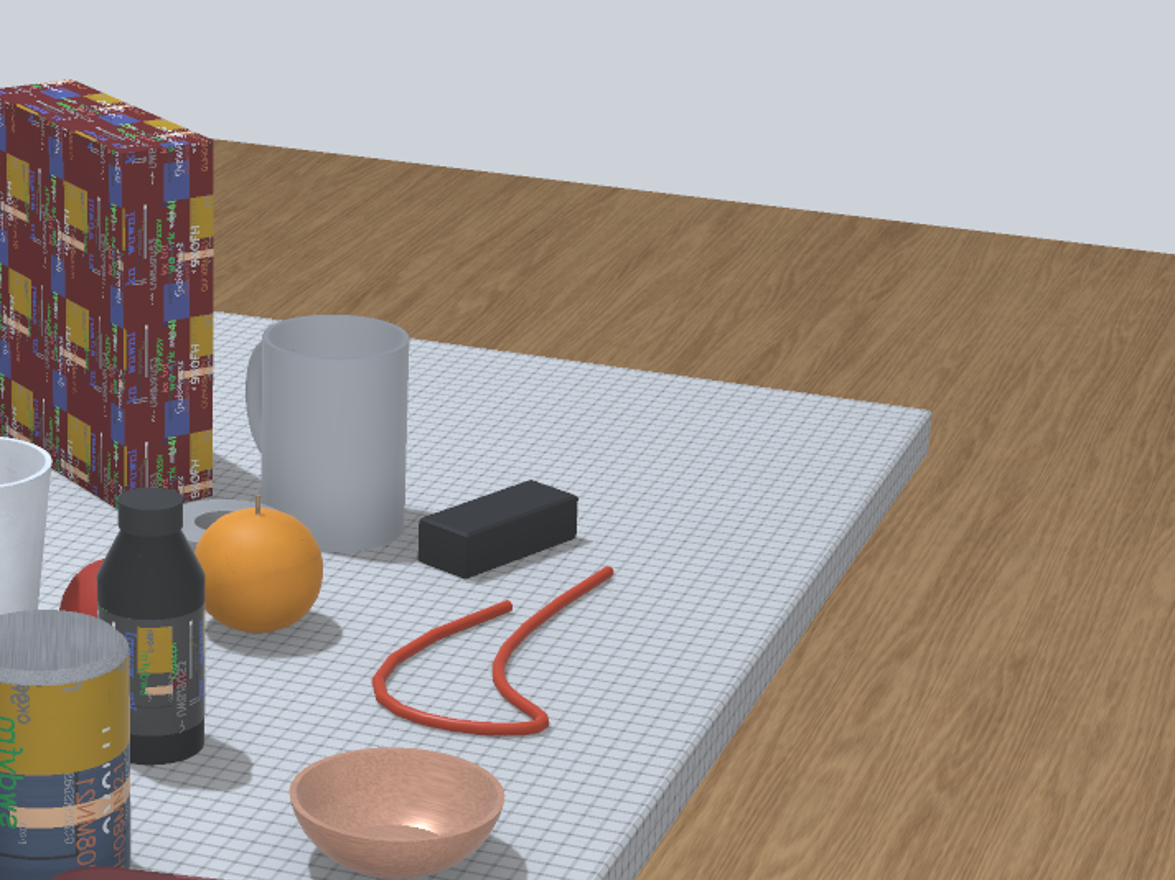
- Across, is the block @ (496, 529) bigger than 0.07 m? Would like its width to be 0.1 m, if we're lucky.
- Nope
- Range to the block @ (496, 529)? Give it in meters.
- 1.76 m
